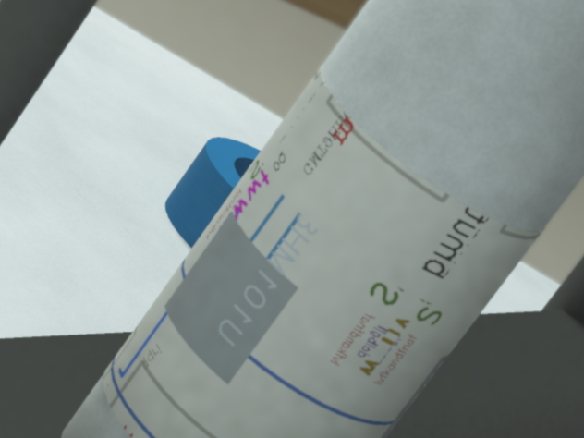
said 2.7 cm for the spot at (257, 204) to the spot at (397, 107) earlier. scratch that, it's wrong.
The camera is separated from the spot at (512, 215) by 44.1 cm.
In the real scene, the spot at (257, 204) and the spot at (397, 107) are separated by 3.3 cm, point to point.
